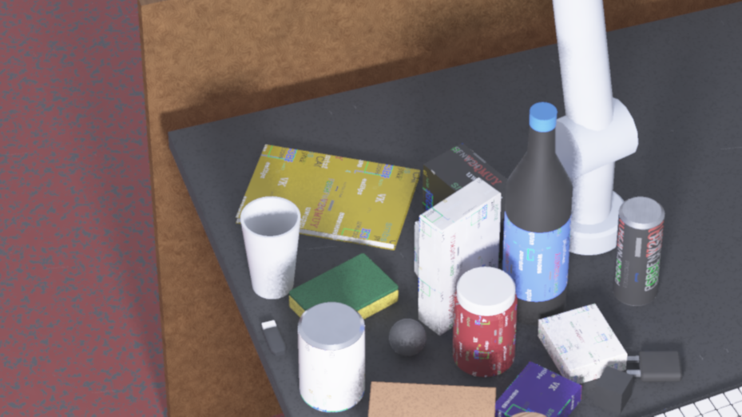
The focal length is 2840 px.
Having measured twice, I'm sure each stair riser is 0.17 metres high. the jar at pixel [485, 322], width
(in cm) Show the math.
Distance from the camera ≈ 319.8 cm
Edge pixels: (454, 321), (515, 322)
Apparent size = √((515 − 454)² + (322 − 321)²) = 61 px
True size = distance from the camera × apparent size ÷ focal length = 319.8 × 61 ÷ 2840 = 6.9 cm
